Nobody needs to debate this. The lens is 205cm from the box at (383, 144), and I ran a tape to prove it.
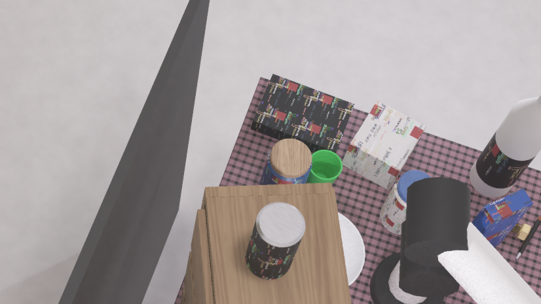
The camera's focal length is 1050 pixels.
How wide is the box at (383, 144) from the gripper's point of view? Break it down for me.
Depth ≈ 205.0 cm, as given
Opposite edges: (357, 131), (407, 158)
Apparent size = √((407 − 357)² + (158 − 131)²) = 57 px
Actual size = depth × apparent size ÷ focal length = 205.0 × 57 ÷ 1050 = 11.1 cm
